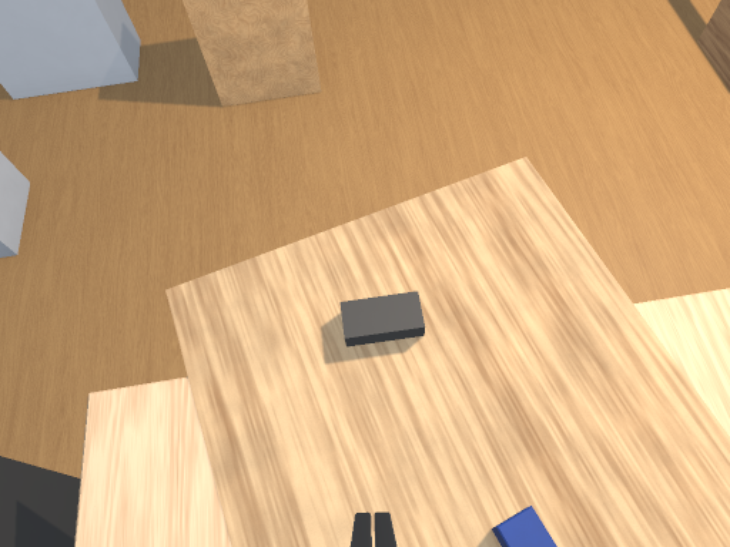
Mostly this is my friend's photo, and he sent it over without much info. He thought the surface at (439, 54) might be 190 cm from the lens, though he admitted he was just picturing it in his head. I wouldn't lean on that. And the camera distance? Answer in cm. roughly 186.2 centimeters
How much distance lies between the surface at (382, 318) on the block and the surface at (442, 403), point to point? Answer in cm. roughly 8.3 centimeters
